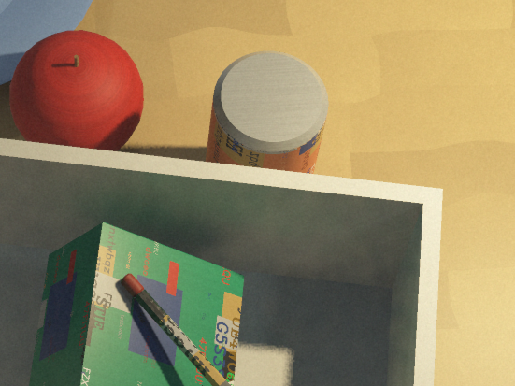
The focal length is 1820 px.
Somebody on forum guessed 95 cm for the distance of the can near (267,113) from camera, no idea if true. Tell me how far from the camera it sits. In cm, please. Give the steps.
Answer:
True size ~ 6.5 cm
Edges: (212, 103), (326, 116)
Size in pixels = sqrt((326 - 212)**2 + (116 - 103)**2) = 115 px
Depth = focal length * true size / size in pixels = 1820 * 6.5 / 115 = 102.9 cm
